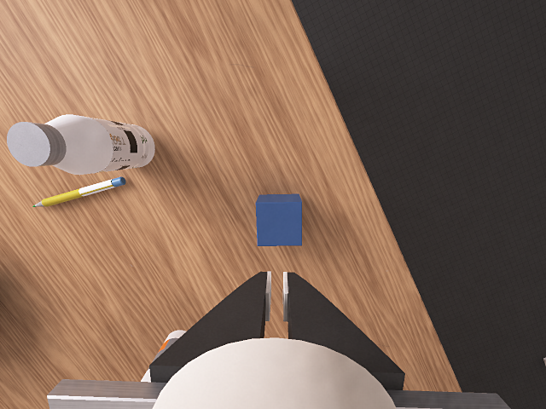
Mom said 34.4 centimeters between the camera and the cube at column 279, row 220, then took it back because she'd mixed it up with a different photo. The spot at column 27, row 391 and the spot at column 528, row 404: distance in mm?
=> Between the spot at column 27, row 391 and the spot at column 528, row 404, the distance is 1968 mm.
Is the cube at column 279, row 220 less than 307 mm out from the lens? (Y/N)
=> Y
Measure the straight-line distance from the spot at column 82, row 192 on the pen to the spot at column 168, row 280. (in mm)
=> Between the spot at column 82, row 192 on the pen and the spot at column 168, row 280, the distance is 150 mm.
